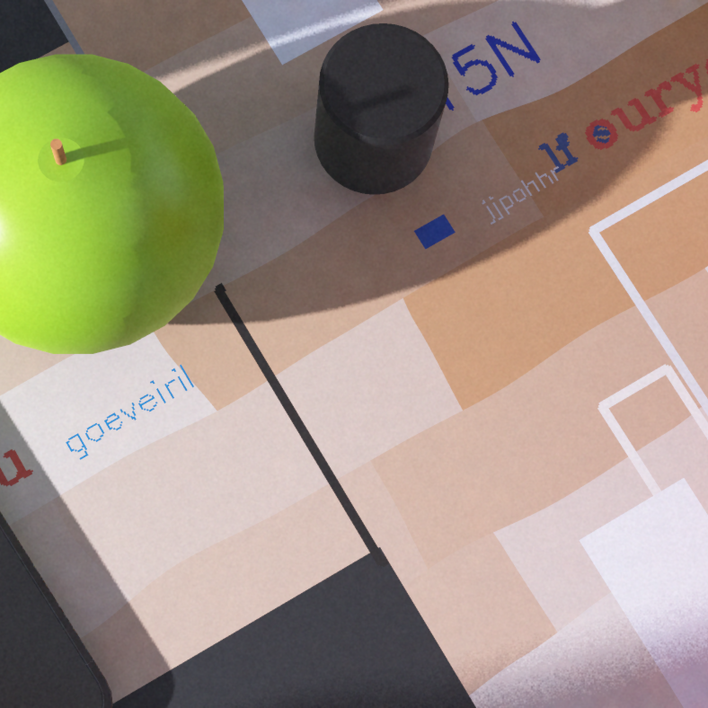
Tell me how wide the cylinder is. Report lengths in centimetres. In reality, the cylinder is 2.9 cm wide.
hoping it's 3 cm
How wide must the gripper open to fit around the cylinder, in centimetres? In reality, the cylinder is 2.9 cm wide.
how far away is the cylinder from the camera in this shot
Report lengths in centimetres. The distance between the lens and the cylinder is 42.9 cm.
